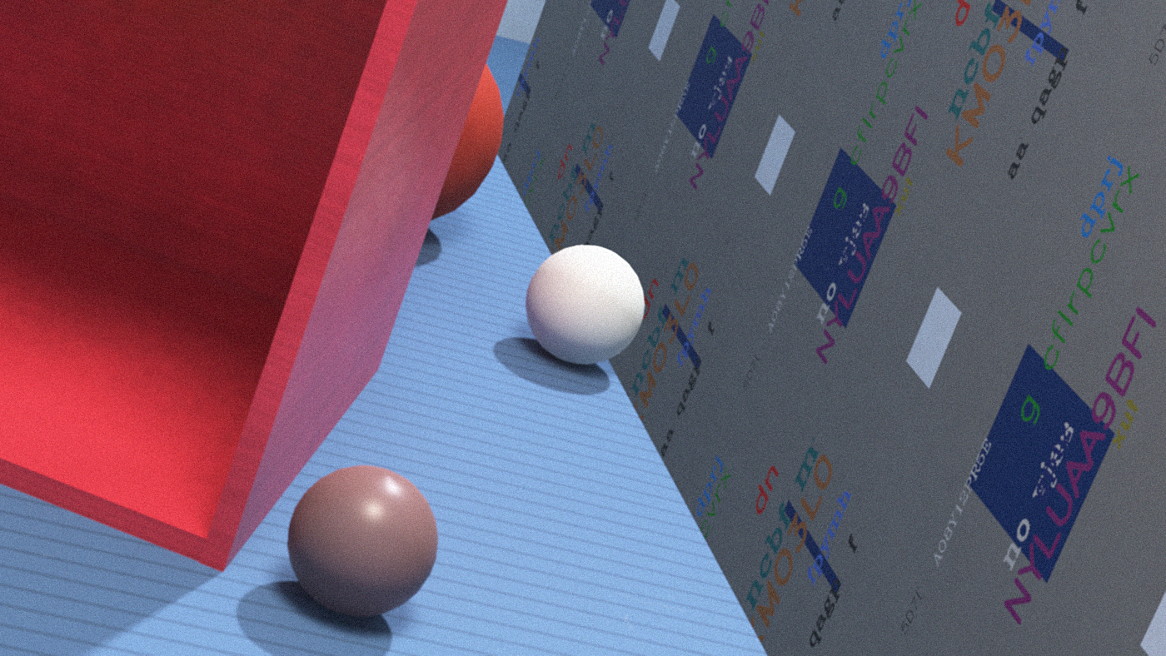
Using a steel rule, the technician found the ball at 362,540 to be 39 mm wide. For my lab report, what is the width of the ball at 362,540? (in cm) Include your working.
Physical size = 3.9 cm (from the question)
So the width is 3.9 cm.
